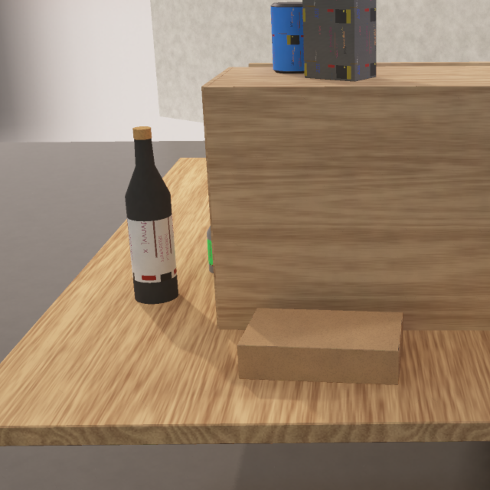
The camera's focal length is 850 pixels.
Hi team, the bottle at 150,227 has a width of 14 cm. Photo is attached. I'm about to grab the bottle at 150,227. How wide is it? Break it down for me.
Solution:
Real span = 14.0 cm (from the question)
So the width is 14.0 cm.
